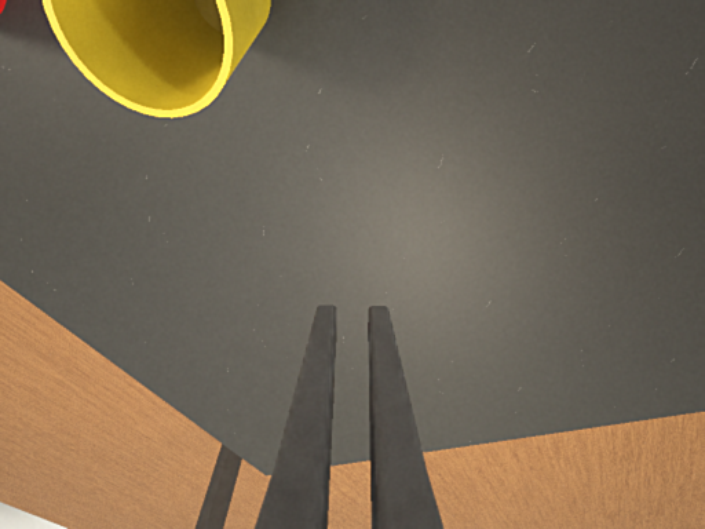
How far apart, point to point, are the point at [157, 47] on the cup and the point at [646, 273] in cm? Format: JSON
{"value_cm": 40.1}
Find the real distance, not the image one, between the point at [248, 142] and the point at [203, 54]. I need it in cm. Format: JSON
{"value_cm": 7.9}
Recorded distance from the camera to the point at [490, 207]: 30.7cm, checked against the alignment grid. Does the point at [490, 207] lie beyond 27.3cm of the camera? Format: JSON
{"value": true}
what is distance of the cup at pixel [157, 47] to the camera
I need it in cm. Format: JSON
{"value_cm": 19}
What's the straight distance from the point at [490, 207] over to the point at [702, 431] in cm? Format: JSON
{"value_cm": 265}
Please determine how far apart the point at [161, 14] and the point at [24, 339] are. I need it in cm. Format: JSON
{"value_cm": 231.6}
